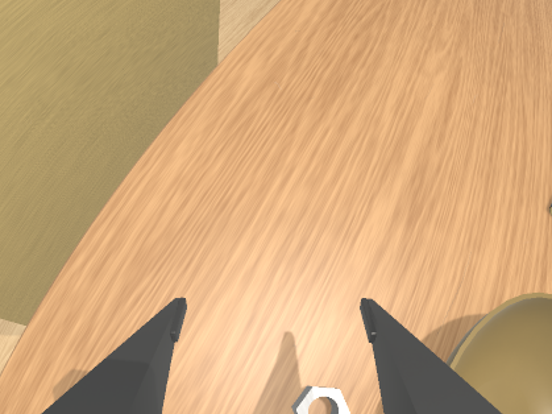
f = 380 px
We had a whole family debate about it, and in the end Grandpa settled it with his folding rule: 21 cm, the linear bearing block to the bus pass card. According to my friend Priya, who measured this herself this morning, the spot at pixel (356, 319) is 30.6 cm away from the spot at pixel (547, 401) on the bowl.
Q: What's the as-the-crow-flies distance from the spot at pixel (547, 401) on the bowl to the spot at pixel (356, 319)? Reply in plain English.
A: I get 30.6 cm.
